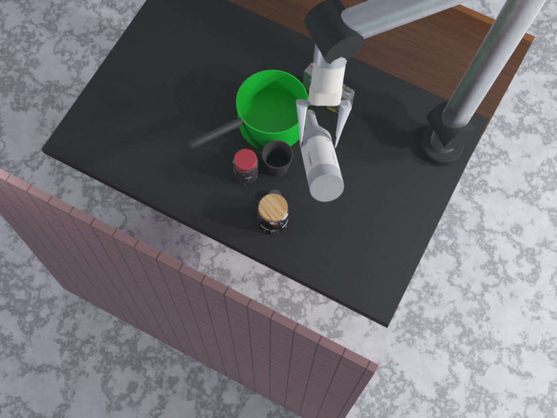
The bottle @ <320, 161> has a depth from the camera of 1.8 m.
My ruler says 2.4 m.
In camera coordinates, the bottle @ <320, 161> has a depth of 2.4 m.
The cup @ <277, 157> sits 3.1 m from the camera.
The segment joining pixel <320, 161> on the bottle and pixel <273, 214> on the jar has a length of 0.5 m.
